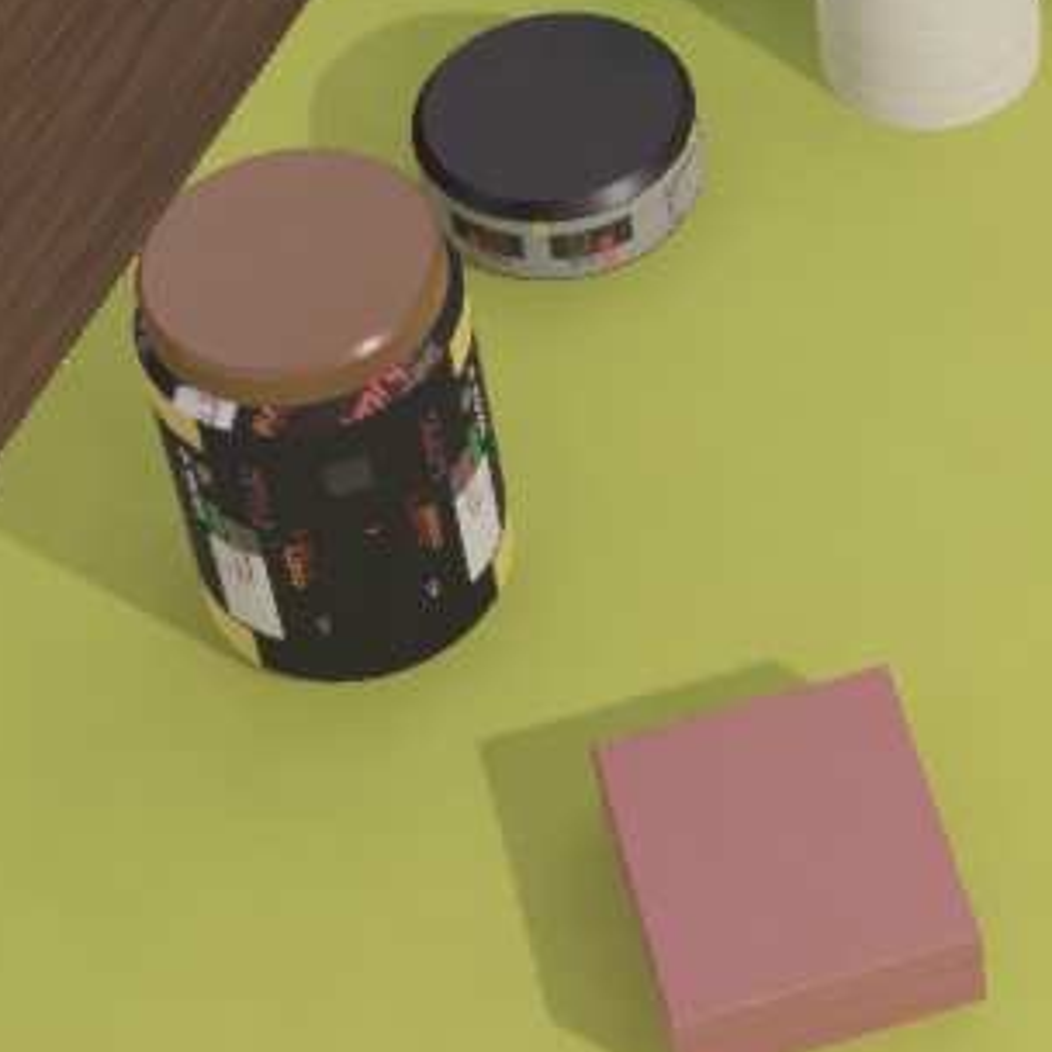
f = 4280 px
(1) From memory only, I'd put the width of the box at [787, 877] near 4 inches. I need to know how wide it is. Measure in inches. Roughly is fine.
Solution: Around 3 inches, I'd say.
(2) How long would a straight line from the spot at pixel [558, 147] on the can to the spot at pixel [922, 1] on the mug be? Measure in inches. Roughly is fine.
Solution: The distance is about 5 inches.
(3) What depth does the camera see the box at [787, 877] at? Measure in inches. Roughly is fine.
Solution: 43 inches, roughly.
